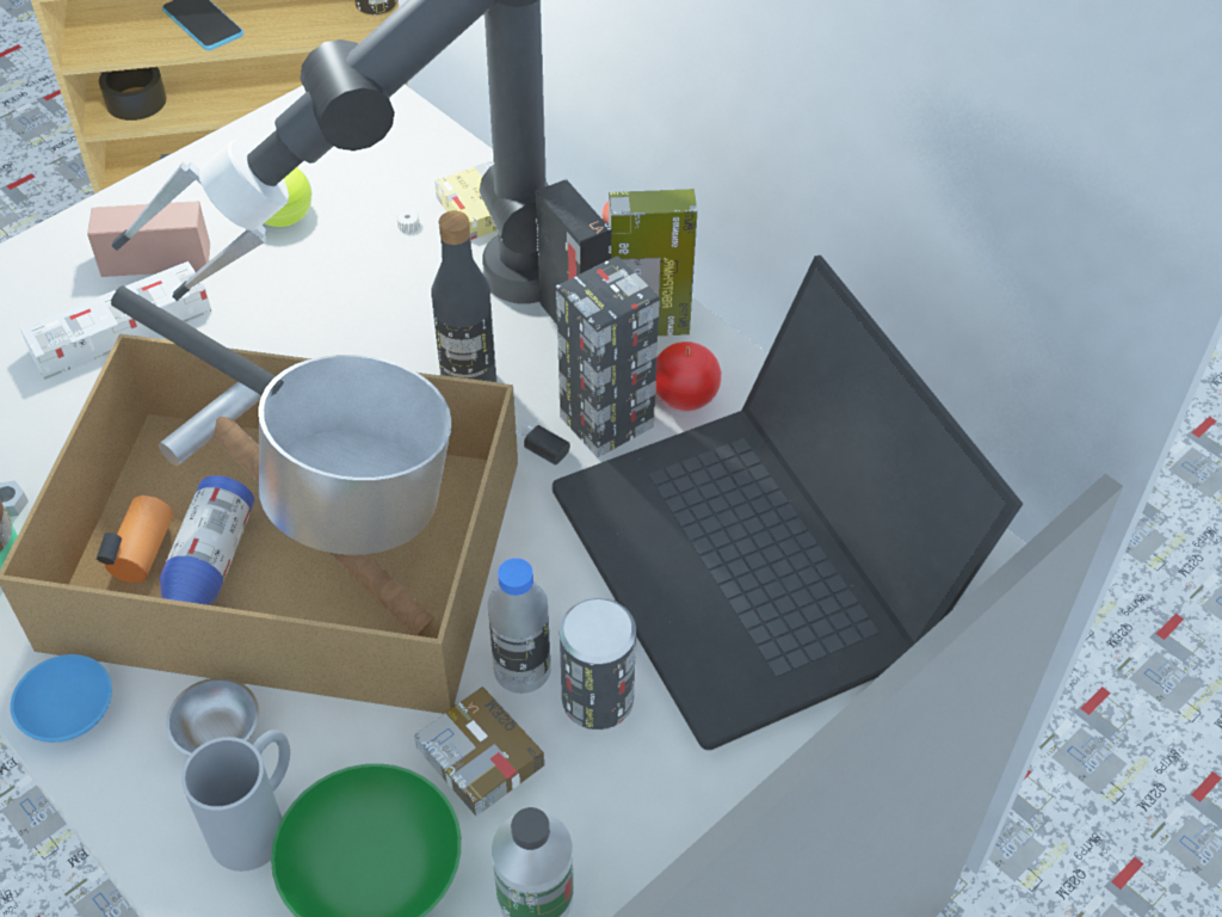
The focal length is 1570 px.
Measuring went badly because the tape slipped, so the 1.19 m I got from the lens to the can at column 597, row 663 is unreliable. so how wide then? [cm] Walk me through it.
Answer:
Depth ≈ 135.3 cm
Edges: (561, 664), (634, 664)
Size in pixels = 634 − 561 = 73 px
Physical size = depth × size in pixels / focal length = 135.3 × 73 / 1570 = 6.3 cm
